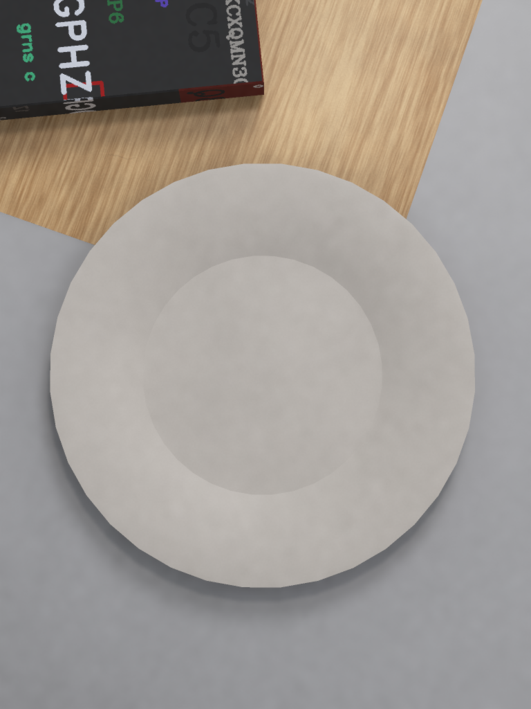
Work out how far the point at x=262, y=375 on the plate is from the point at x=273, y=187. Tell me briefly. Around 0.093 m.
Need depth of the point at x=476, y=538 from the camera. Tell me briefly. Looks like 0.745 m.
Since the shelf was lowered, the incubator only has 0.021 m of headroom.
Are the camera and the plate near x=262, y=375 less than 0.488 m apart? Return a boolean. false
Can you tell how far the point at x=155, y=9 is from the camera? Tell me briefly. Maybe 0.746 m.
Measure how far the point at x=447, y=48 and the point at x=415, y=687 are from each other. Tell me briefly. Estimated: 0.32 m.
